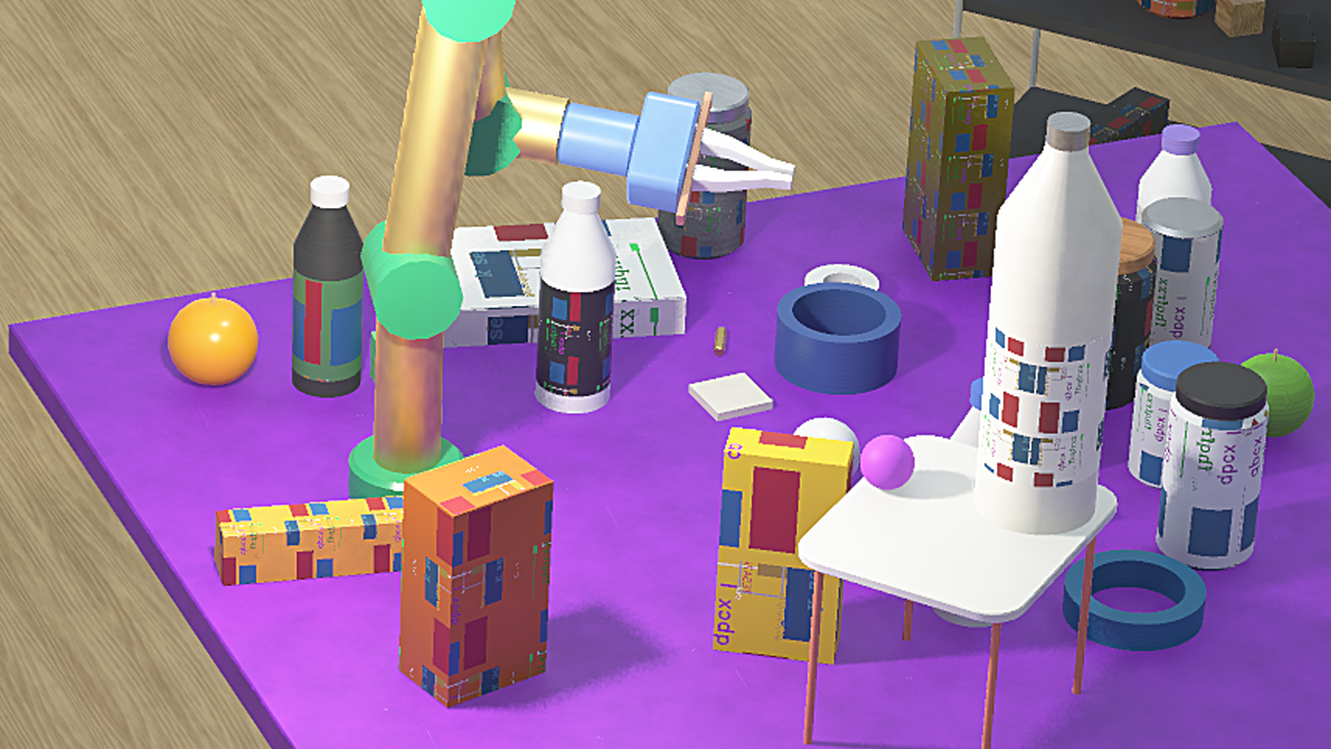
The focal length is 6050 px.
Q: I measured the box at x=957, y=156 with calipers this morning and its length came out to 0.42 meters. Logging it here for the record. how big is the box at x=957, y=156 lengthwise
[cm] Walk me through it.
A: Physical size ≈ 42.0 cm (given)
There's nothing to calculate: the length is 42.0 cm.
